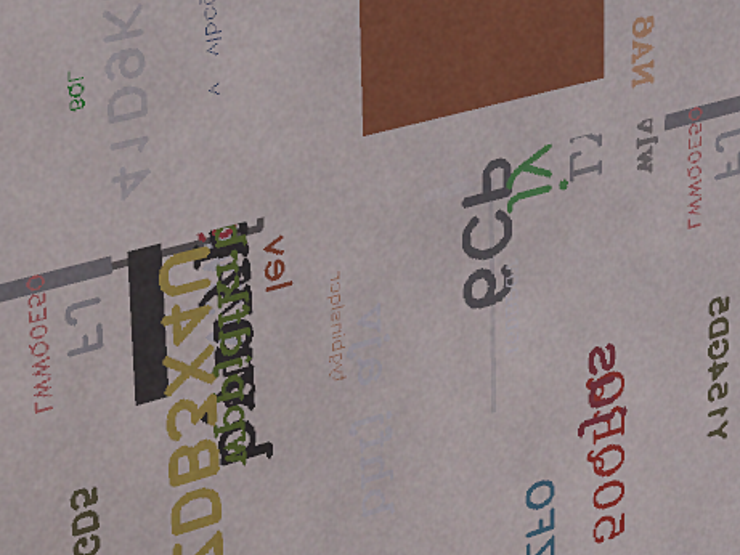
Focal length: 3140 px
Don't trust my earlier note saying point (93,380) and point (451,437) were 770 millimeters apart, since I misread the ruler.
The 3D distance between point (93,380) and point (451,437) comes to 61 millimeters.
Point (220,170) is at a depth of 395 millimeters.
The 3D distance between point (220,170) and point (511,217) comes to 50 millimeters.
